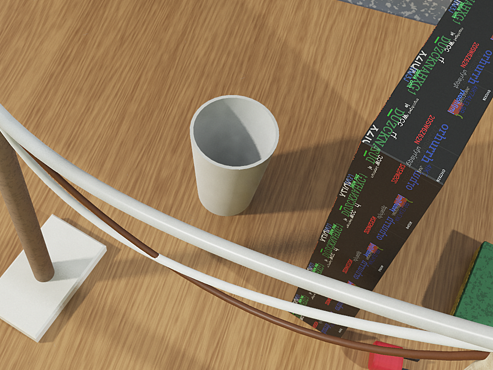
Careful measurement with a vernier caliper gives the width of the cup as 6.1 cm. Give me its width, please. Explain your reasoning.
Physical span = 6.1 cm (as stated)
No estimate is needed, so the answer is 6.1 cm.
